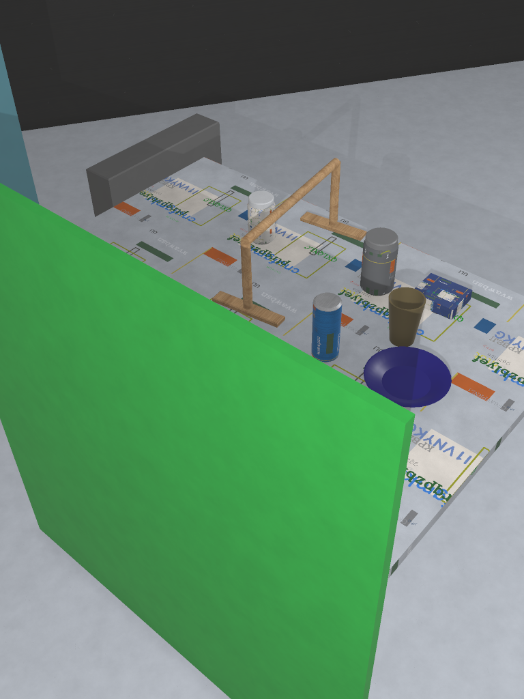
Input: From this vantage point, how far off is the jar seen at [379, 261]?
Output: about 158 centimeters
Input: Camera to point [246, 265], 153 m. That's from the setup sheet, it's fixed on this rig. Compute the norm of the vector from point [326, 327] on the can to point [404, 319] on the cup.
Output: about 15 centimeters
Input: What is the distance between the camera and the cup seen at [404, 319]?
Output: about 147 centimeters
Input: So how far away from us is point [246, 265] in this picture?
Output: About 153 centimeters, going by the photo. Is 153 m a typo?
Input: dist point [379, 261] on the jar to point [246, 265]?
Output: about 27 centimeters
